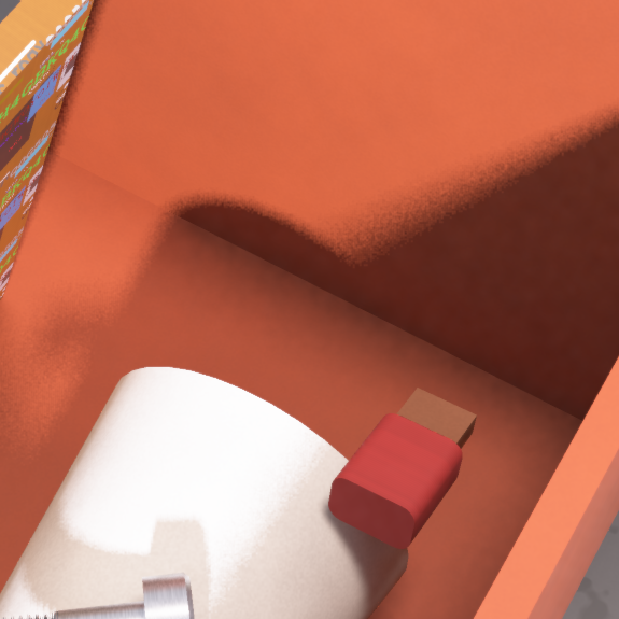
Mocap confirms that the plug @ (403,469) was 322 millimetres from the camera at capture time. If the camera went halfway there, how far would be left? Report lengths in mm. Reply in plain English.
It works out to 161 millimetres.
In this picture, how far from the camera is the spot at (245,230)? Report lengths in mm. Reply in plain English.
Measured from the camera, the spot at (245,230) is 434 millimetres away.
